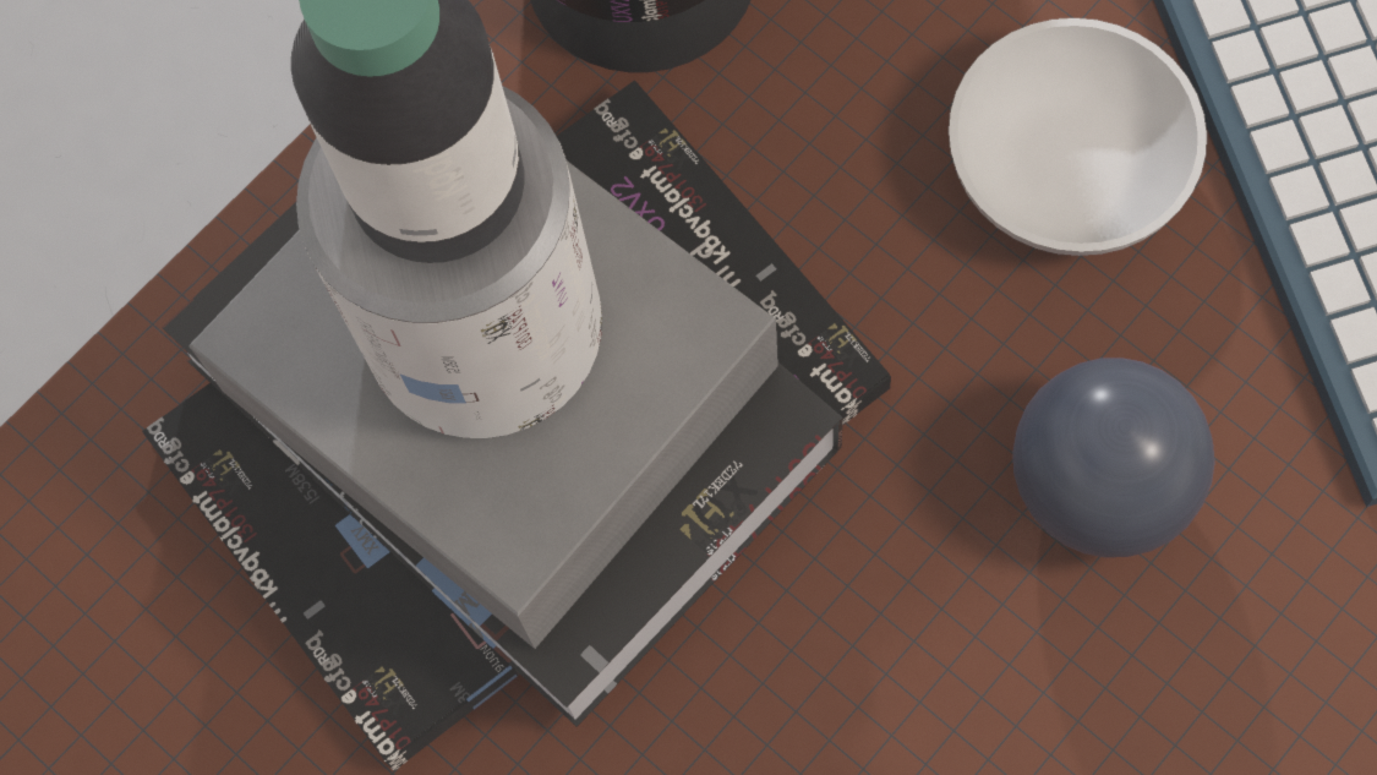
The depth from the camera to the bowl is 84.1 centimeters.
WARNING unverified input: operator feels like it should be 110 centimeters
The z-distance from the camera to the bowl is 84.1 centimeters.
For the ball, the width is 6.5 centimeters.
